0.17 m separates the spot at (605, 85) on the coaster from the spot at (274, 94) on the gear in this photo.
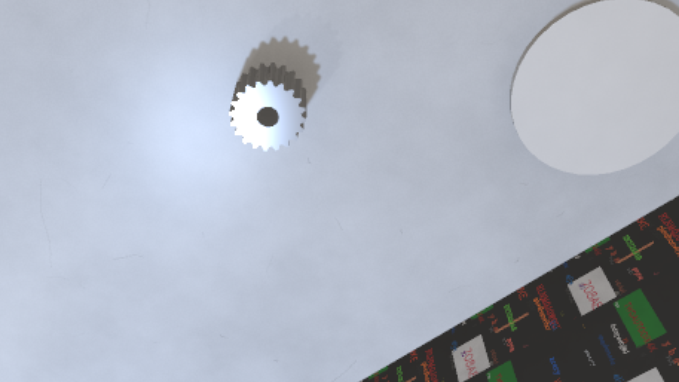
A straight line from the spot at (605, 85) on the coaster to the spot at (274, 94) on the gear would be 0.17 m long.
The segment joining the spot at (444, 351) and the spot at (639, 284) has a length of 0.283 m.
